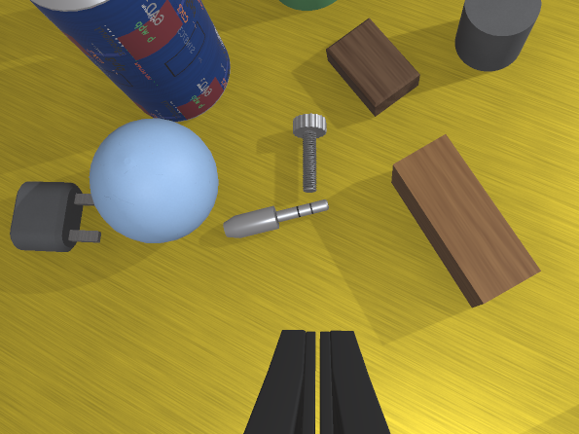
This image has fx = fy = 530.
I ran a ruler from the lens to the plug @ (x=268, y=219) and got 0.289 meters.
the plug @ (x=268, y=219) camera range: 0.289 meters.
